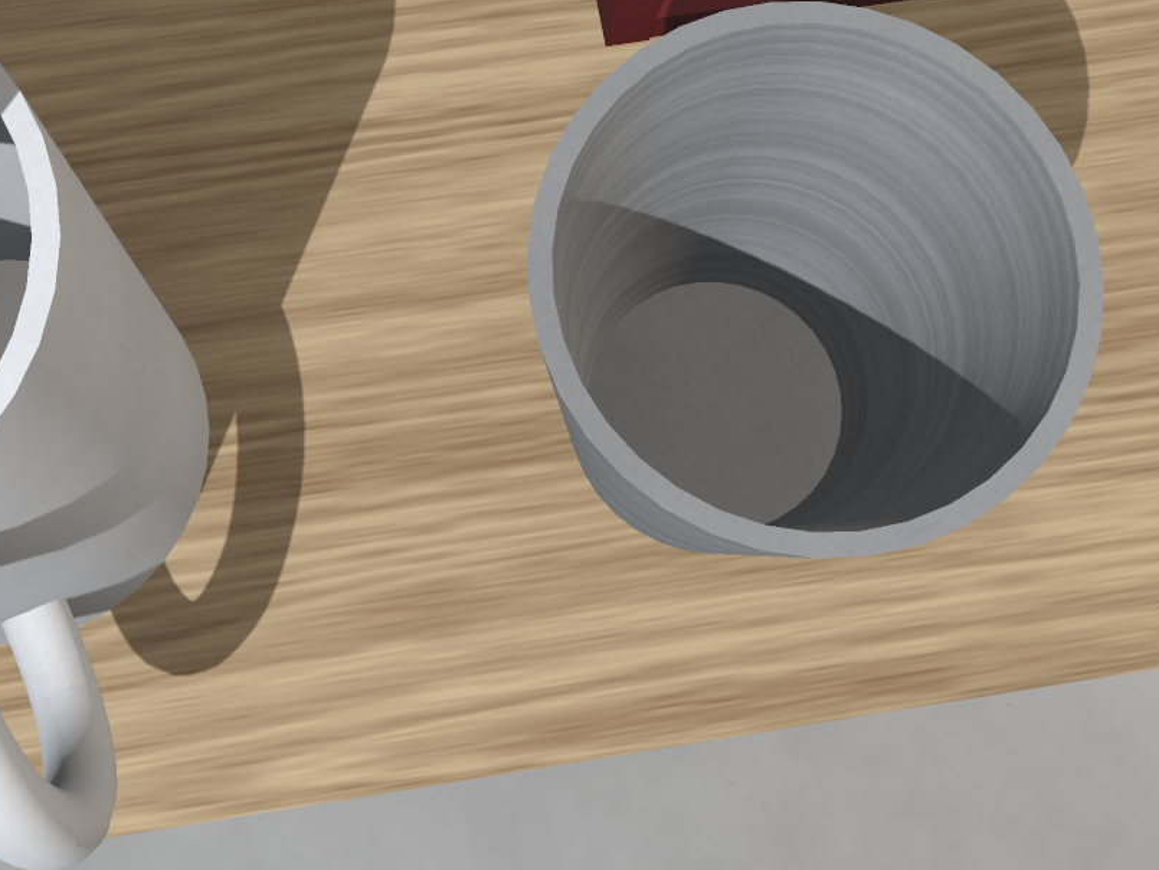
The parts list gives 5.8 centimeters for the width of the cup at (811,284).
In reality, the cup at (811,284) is 5.8 centimeters wide.
